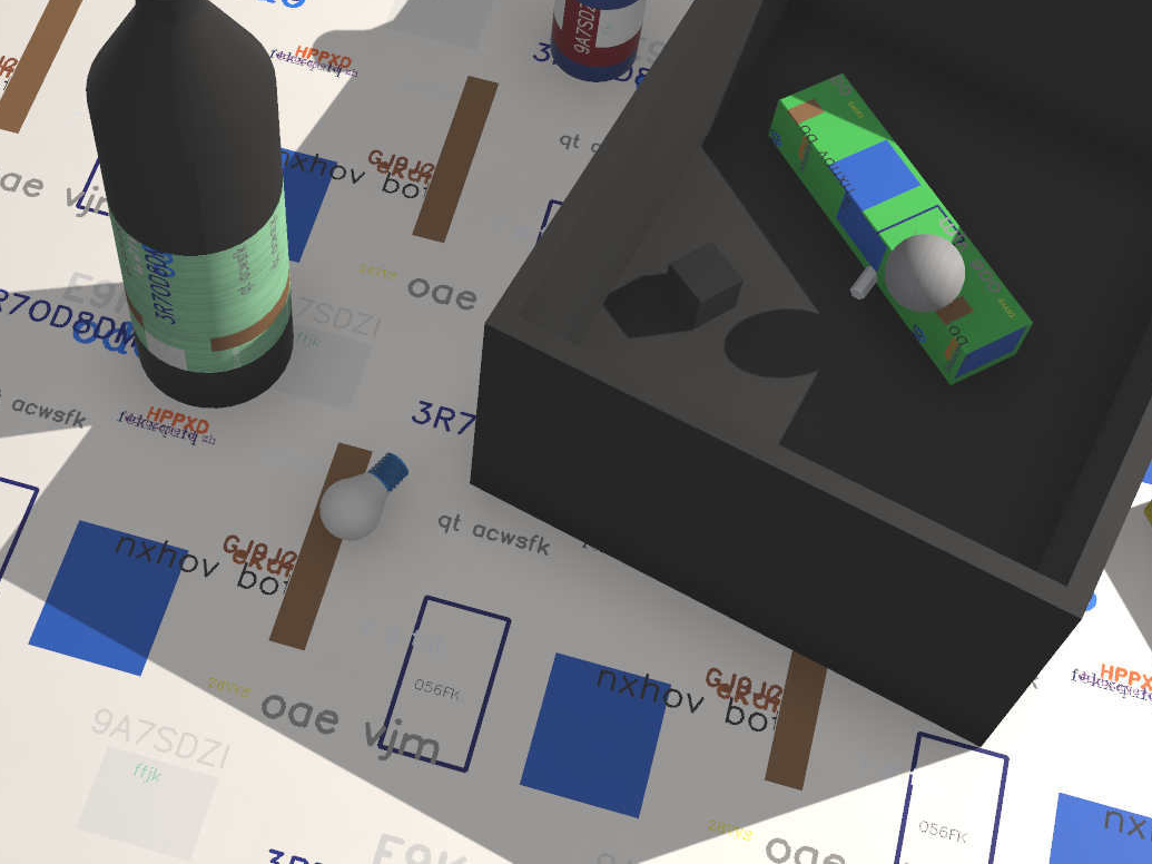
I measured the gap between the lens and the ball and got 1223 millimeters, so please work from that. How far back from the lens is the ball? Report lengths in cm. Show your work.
Depth ≈ 122.3 cm (as stated)
So the depth is 122.3 cm.
